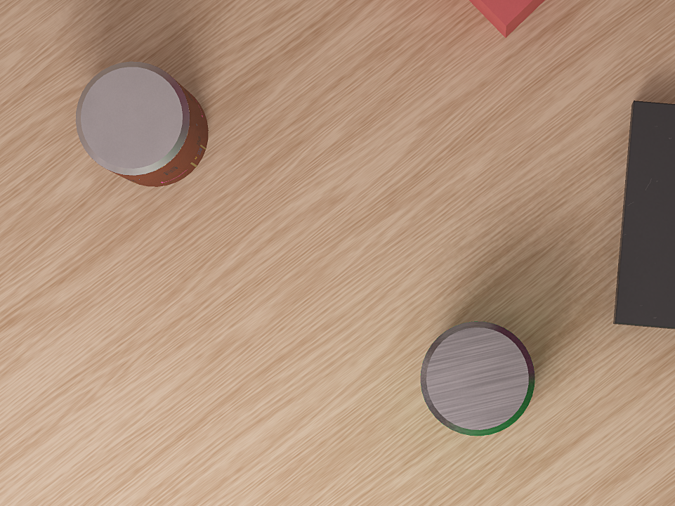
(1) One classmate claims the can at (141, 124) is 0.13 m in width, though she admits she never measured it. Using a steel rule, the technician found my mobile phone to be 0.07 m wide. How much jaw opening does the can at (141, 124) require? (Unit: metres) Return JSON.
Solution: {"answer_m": 0.07}
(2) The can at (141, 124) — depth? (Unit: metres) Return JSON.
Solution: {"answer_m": 1.55}
